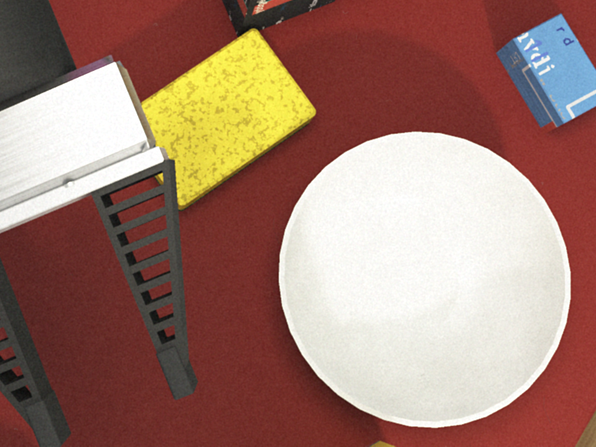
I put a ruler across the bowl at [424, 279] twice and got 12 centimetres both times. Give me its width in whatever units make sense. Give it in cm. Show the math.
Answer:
Real size ≈ 12.0 cm (your figure)
So the width is 12.0 cm.
